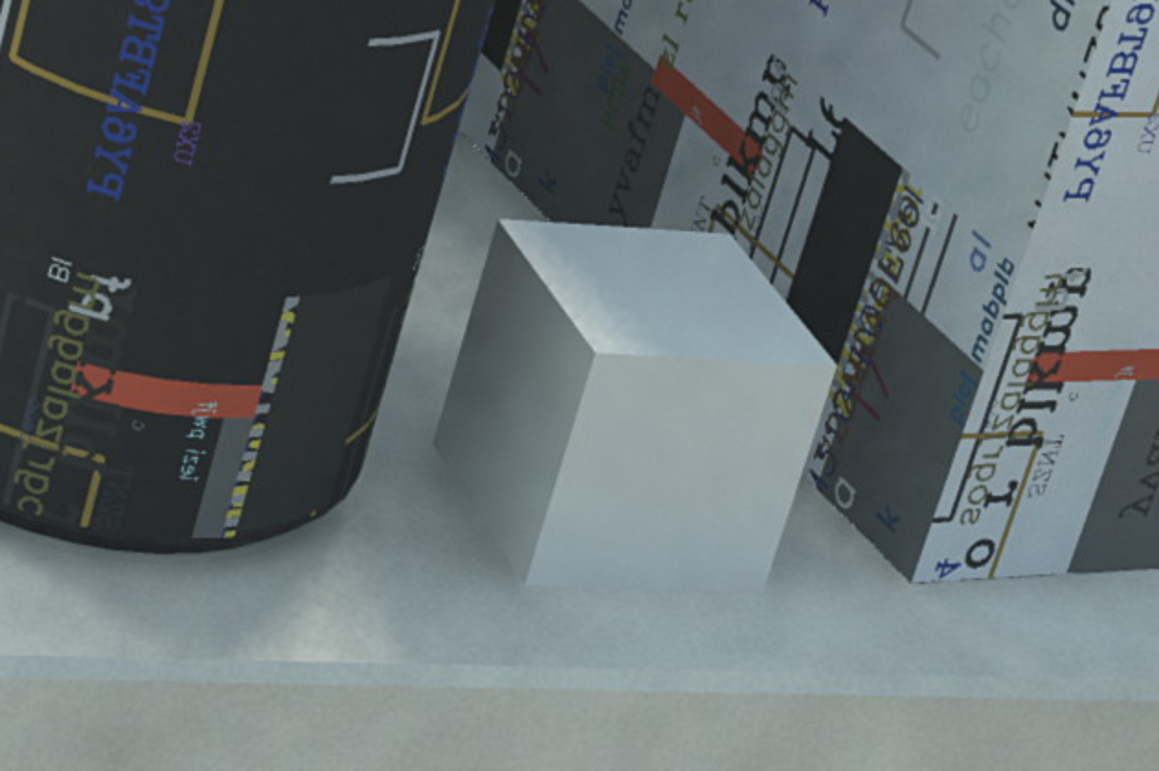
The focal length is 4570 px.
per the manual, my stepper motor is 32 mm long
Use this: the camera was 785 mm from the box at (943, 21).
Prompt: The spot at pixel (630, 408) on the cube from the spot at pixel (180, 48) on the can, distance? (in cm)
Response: 10.8 cm

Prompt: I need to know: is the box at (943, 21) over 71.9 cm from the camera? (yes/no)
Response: yes

